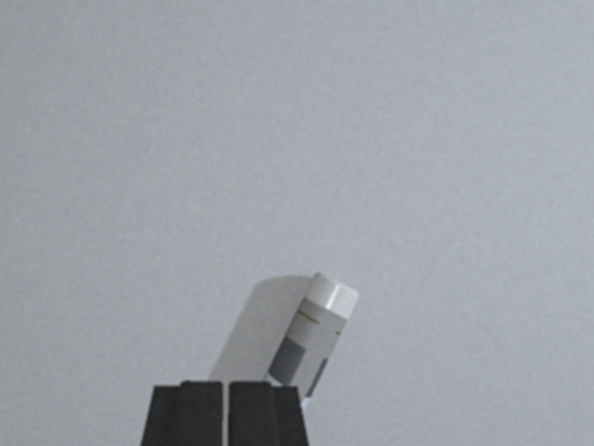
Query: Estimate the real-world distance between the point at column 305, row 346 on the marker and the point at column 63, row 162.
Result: 125mm.
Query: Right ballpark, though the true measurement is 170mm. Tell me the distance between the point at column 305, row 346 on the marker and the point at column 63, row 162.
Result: 170mm.
